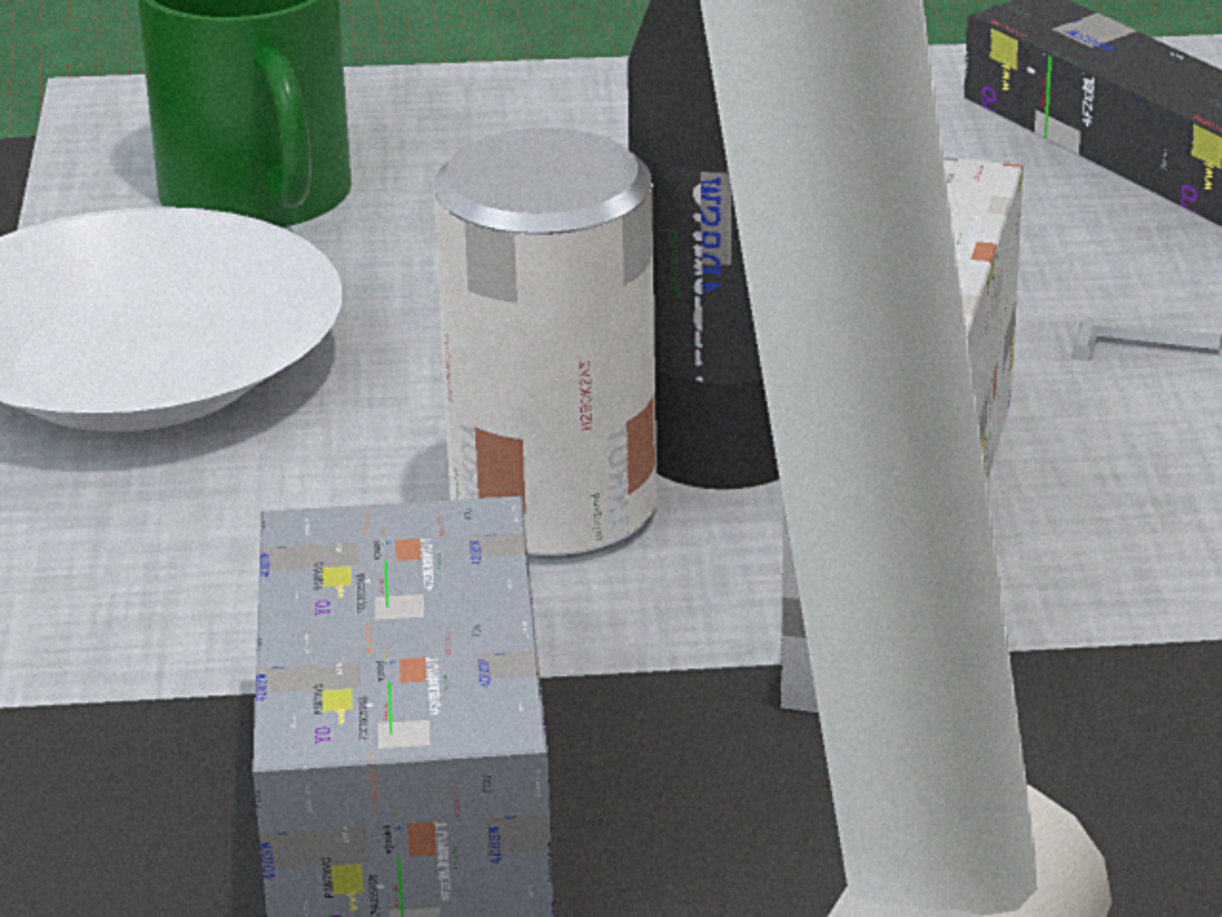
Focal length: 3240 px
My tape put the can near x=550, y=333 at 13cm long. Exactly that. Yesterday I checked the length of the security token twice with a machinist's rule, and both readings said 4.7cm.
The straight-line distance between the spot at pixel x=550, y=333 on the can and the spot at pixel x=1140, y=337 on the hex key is 24.7cm.
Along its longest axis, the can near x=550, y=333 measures 13cm.
